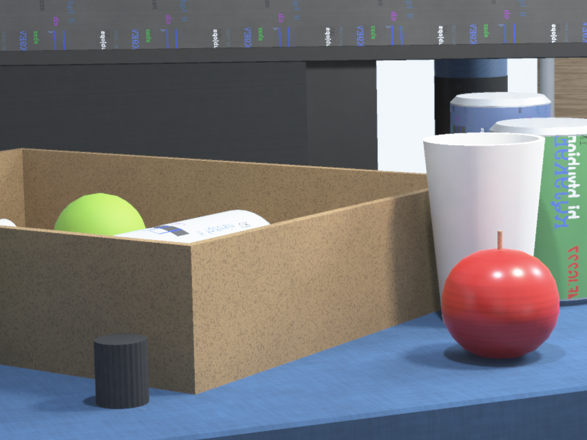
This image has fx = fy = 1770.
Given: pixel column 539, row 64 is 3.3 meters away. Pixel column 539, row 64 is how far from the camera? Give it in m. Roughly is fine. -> 3.3 meters.
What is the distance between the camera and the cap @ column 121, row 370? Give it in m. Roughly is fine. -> 0.85 meters.
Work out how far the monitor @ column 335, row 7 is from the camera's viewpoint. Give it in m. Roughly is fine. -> 1.35 meters.
